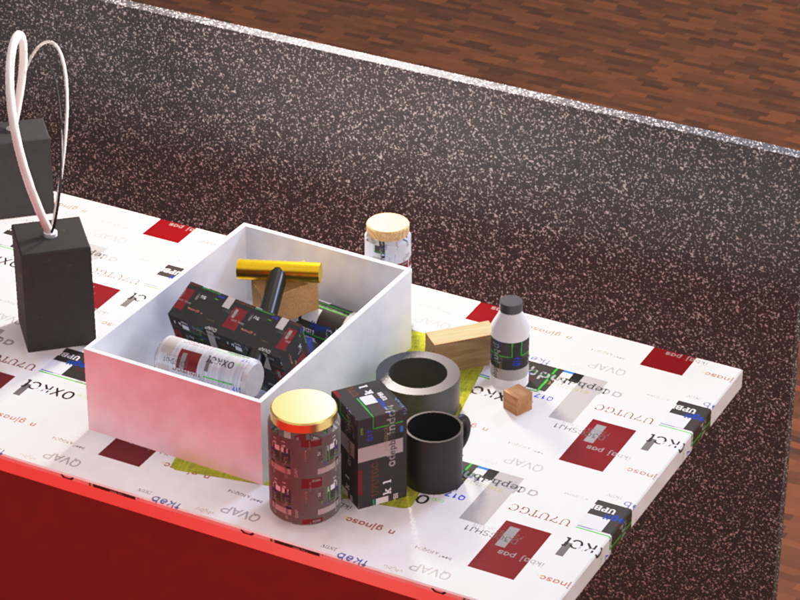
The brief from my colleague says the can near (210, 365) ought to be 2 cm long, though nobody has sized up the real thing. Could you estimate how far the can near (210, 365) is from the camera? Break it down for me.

True size: about 14.1 cm
Endpoints: (157, 348), (263, 381)
Size in the image = sqrt((263 - 157)^2 + (381 - 348)^2) = 111 px
Focal length: about 2770 px
Depth = focal length * true size / size in the image = 2770 * 14.1 / 111 = 351.9 cm
